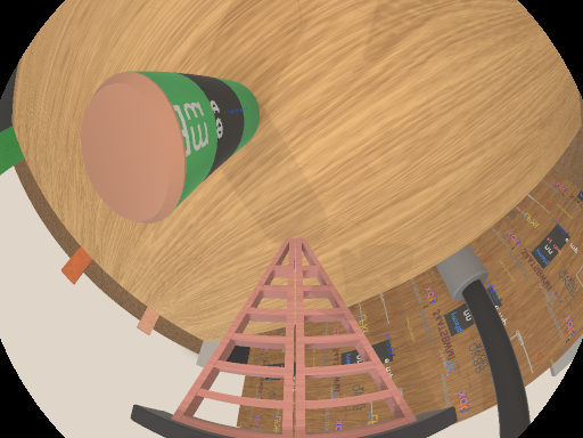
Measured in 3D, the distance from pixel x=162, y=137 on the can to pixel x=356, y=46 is 16 cm.
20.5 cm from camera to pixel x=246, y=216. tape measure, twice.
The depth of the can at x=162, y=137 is 4.6 cm.
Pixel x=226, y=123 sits 8.1 cm from the camera.
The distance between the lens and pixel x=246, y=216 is 20.5 cm.
